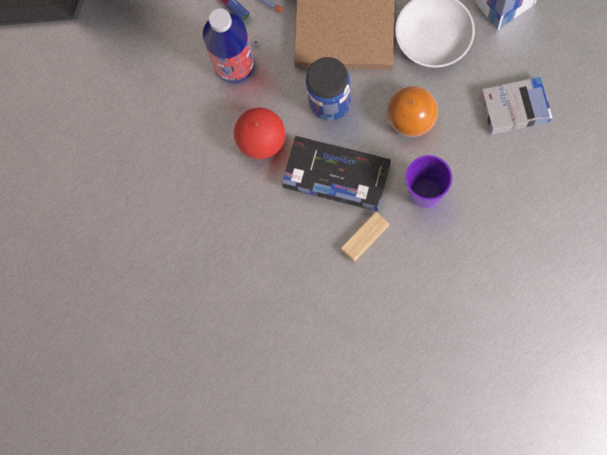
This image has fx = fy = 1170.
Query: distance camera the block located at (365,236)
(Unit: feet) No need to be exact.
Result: 6 ft
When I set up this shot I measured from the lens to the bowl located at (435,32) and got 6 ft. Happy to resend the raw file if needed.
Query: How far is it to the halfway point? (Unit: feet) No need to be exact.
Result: 3 ft
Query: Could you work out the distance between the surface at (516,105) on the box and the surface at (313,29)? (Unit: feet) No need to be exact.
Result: 1 ft
